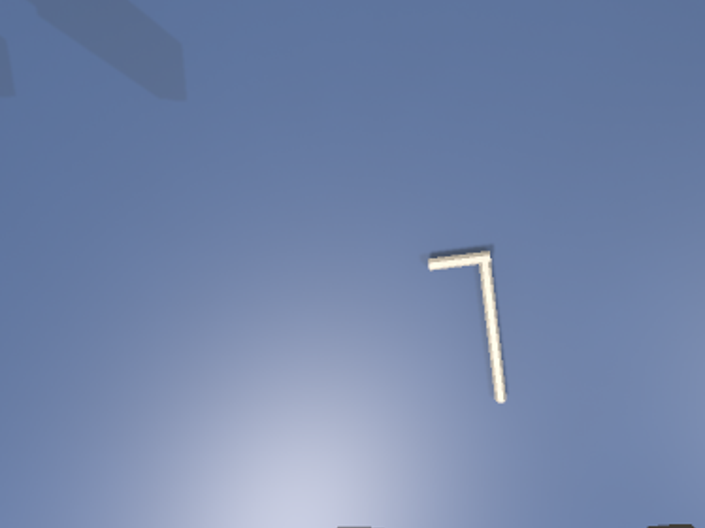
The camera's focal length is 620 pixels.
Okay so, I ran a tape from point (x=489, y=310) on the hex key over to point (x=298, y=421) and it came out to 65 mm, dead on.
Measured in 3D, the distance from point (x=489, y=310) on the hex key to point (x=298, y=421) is 65 mm.
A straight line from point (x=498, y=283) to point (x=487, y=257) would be 9 mm long.
